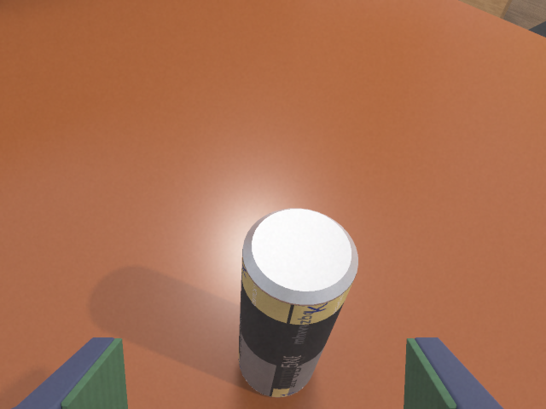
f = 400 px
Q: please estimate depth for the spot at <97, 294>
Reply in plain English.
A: The z-distance from the camera to the spot at <97, 294> is 11.9 inches.
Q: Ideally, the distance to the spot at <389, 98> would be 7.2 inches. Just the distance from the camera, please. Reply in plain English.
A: The camera sees the spot at <389, 98> at a depth of 20.1 inches.
